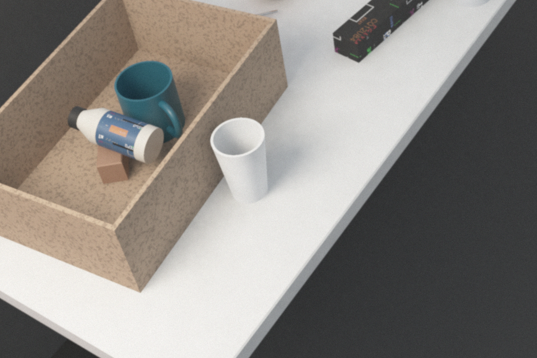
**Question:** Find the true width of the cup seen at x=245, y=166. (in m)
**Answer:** ~0.056 meters

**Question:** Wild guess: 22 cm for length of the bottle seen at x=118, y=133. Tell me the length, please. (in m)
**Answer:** ~0.131 meters

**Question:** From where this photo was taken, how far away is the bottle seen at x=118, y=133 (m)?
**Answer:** ~1.183 meters

